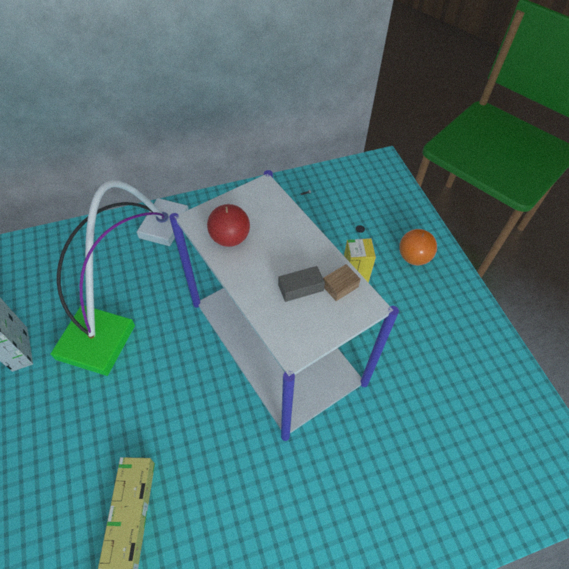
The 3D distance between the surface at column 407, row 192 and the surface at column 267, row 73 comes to 442 mm.
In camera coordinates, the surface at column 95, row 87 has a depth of 1053 mm.
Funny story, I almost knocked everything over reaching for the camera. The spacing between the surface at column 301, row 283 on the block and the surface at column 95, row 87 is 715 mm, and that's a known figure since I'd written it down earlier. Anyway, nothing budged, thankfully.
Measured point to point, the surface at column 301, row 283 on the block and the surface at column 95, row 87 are 715 mm apart.
